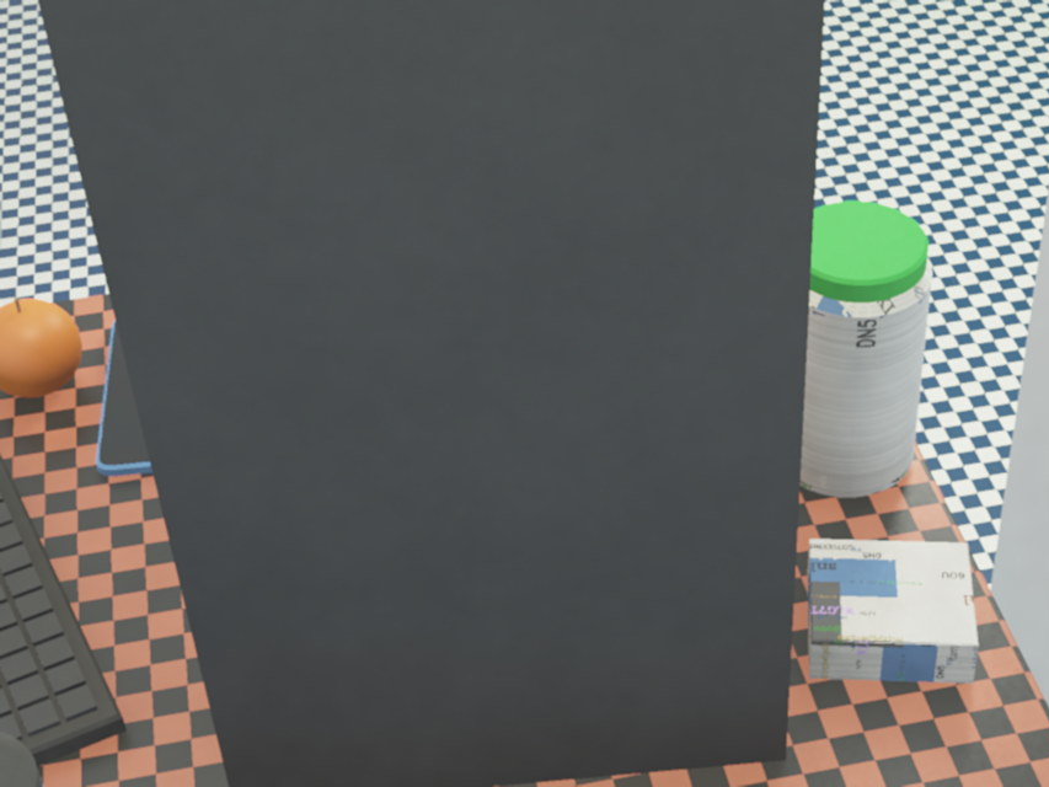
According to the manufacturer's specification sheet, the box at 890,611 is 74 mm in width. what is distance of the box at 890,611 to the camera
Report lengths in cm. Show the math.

Physical span ~ 7.4 cm, as given
Edges: (808, 609), (974, 613)
Span in the image = sqrt((974 - 808)**2 + (613 - 609)**2) = 166 px
Focal length ~ 1970 px
Distance from the camera = focal length * physical span / span in the image = 1970 * 7.4 / 166 = 87.8 cm
